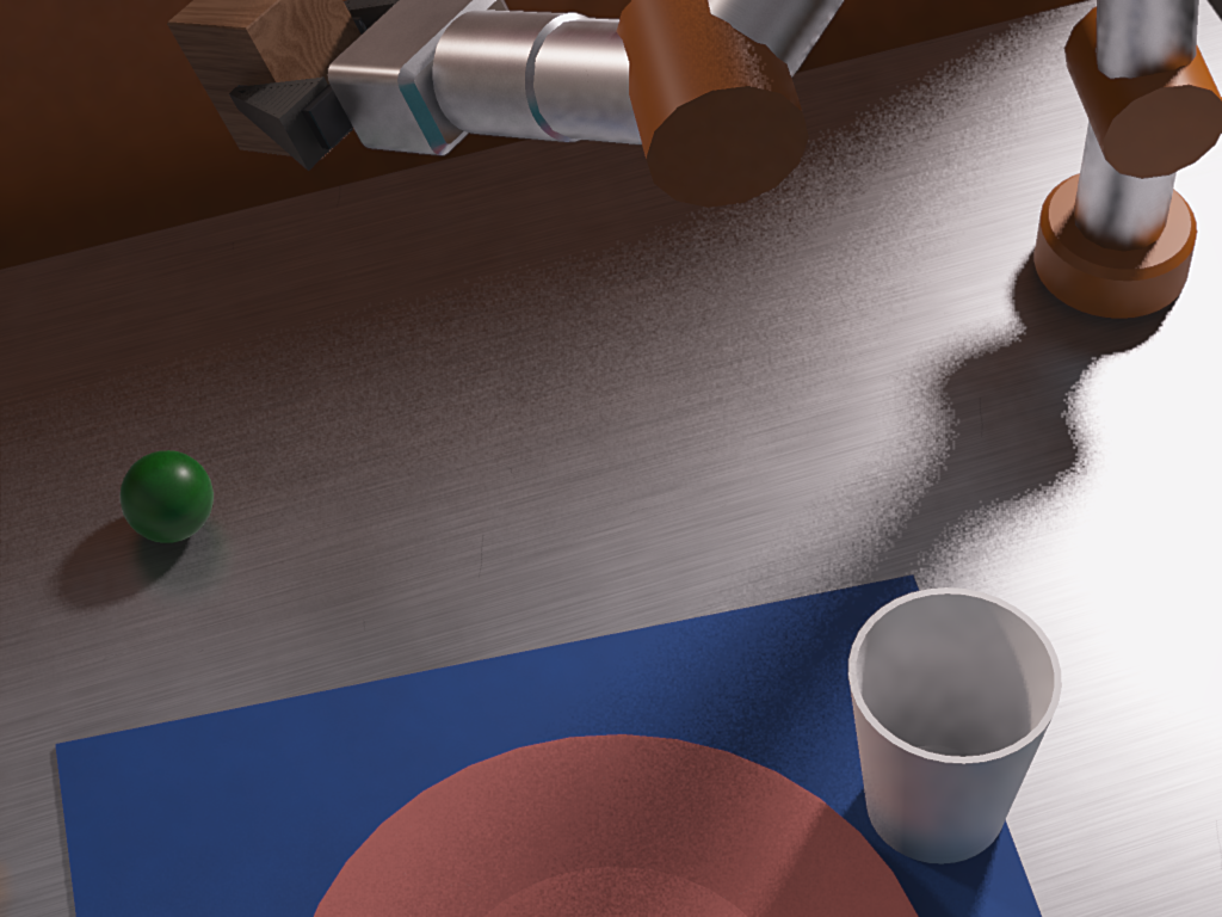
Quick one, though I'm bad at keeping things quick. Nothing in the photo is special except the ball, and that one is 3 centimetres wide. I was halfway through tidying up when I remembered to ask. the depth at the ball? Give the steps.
Actual span ≈ 3.0 cm (given)
Edge pixels: (126, 516), (208, 475)
Span in the image = √((208 − 126)² + (516 − 475)²) = 92 px
Focal length ≈ 2720 px
Distance from the camera = focal length × actual span / span in the image = 2720 × 3.0 / 92 = 88.7 cm
